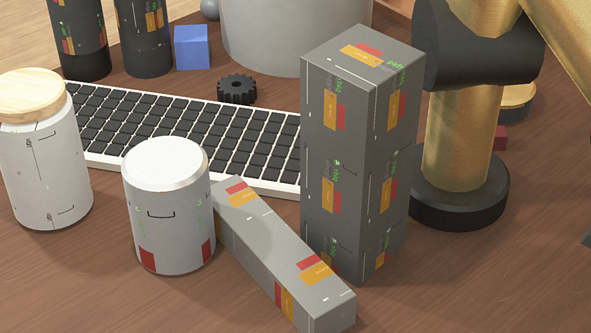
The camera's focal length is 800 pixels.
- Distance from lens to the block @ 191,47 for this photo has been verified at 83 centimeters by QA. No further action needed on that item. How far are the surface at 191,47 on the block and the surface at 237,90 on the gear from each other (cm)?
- I get 8.1 centimeters.
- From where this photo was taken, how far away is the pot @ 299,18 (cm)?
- 78.9 centimeters from the camera.
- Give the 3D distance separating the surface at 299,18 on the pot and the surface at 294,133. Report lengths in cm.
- I get 12.4 centimeters.
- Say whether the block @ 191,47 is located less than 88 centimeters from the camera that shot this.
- yes
